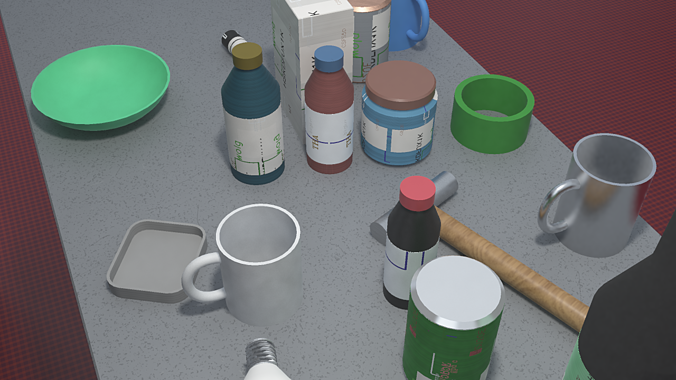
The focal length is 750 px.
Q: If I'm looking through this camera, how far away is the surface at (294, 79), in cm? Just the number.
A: 84
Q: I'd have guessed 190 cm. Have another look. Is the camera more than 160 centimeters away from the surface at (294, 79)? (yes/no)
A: no
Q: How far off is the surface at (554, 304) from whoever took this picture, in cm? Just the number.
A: 68.7
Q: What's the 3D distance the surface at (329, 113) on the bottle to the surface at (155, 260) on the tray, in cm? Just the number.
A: 23.2
